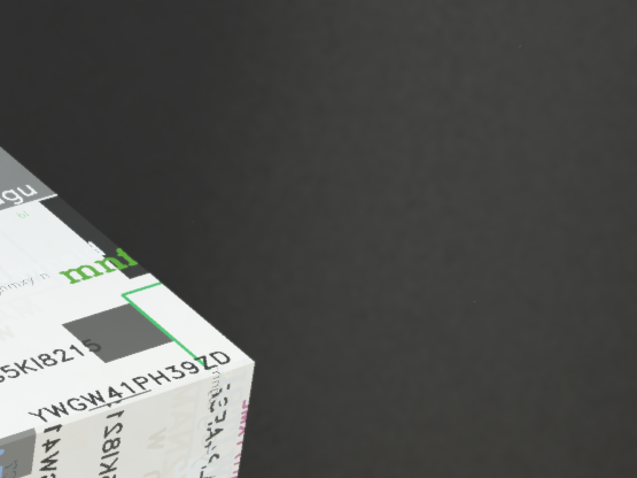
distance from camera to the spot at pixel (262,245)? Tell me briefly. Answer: Roughly 0.974 m.
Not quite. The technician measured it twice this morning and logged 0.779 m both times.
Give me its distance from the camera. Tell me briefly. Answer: It's 0.779 m away.
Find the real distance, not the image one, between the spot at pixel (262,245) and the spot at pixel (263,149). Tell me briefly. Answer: Straight line: 0.017 m.
